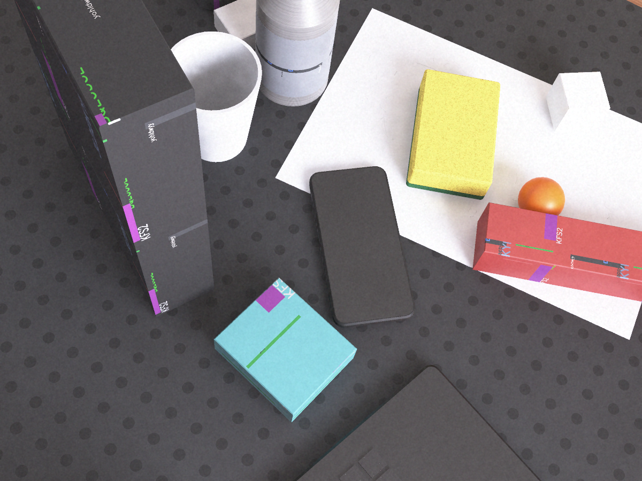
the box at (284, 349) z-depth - 65.4 cm
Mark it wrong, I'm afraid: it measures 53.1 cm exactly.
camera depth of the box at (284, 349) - 53.1 cm
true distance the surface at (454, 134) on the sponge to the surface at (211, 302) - 20.9 cm
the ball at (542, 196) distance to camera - 58.1 cm
